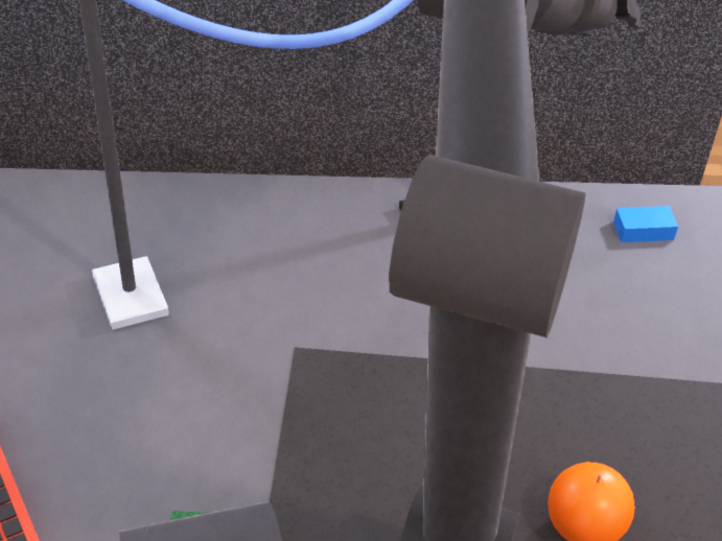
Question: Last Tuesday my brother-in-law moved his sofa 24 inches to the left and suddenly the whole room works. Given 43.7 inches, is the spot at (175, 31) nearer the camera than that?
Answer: Nope.

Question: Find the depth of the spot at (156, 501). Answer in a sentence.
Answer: The camera is separated from the spot at (156, 501) by 44 inches.

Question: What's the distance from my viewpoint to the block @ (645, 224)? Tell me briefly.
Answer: The block @ (645, 224) is at a depth of 55.1 inches.

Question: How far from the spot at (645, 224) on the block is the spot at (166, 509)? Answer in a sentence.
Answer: Going straight from the spot at (645, 224) on the block to the spot at (166, 509) covers 26.1 inches.

